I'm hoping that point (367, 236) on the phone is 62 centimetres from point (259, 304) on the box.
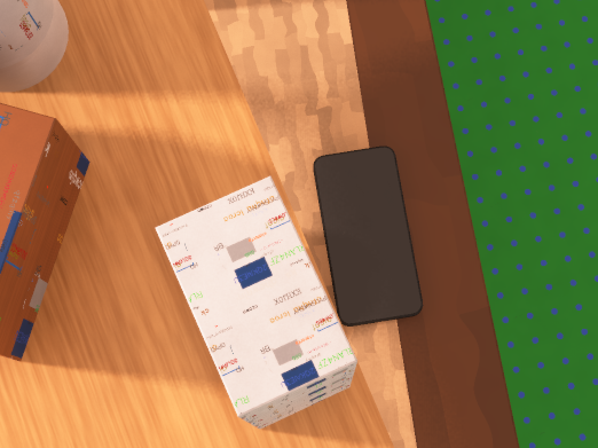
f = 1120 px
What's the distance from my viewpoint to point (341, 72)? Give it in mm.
Approximately 1037 millimeters
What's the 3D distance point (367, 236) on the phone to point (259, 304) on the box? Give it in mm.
Approximately 505 millimeters
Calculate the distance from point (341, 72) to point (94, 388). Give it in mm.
Approximately 475 millimeters
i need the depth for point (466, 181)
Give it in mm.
Approximately 1724 millimeters
